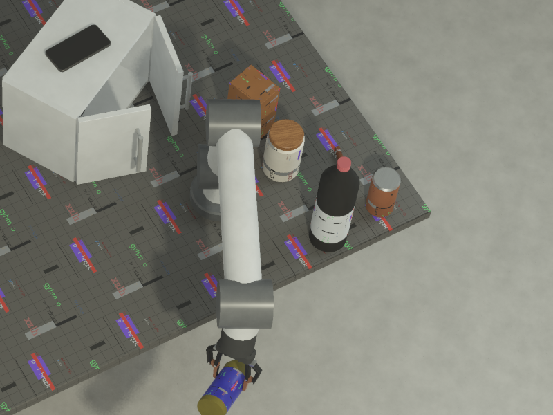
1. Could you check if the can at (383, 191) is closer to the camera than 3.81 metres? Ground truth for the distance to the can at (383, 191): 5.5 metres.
no
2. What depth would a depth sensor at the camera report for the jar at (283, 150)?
5.51 metres.
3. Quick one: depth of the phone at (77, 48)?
5.43 metres from the camera.
